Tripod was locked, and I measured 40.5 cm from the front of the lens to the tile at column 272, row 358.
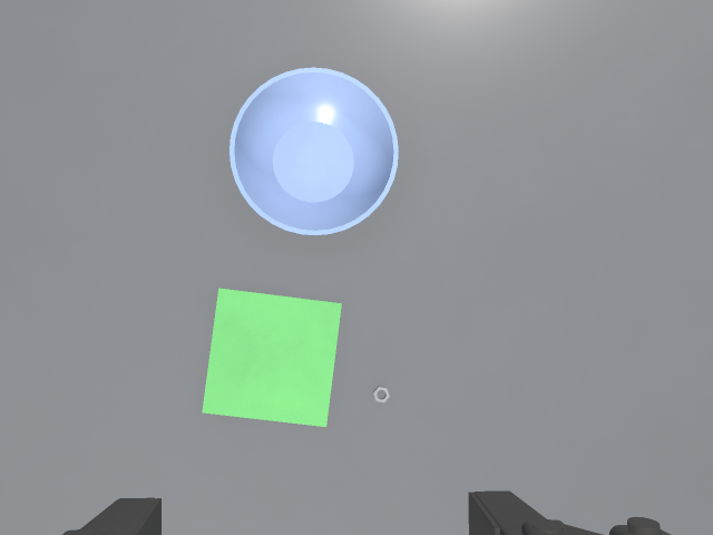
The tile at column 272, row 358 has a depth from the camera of 40.5 cm.
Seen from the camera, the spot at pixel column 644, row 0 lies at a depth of 44.2 cm.
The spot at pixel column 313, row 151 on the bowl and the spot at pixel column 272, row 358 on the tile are 14.1 cm apart.
